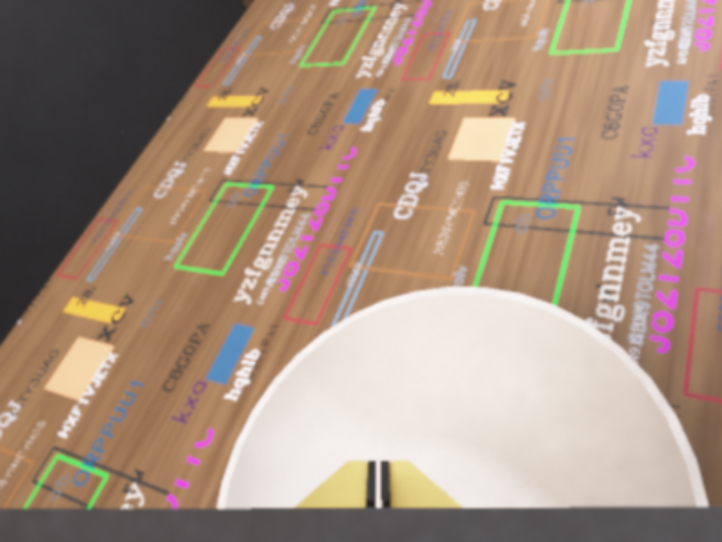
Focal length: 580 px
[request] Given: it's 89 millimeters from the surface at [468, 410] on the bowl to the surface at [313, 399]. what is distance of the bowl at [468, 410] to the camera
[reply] 329 millimeters
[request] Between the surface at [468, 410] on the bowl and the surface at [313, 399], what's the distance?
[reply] 89 millimeters
